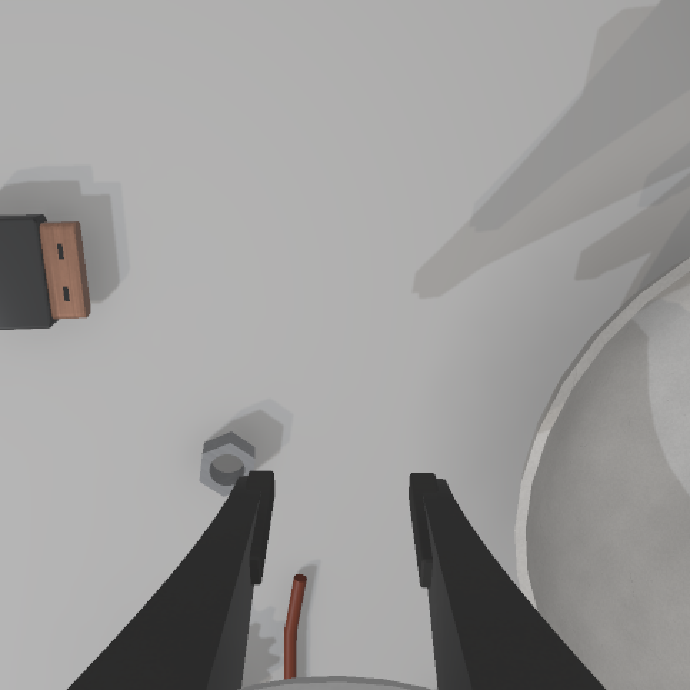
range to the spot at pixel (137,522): 21.5 centimeters.
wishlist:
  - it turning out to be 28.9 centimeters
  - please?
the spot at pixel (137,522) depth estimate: 21.5 centimeters.
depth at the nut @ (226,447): 20.2 centimeters.
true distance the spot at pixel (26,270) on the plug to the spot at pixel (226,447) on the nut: 7.5 centimeters.
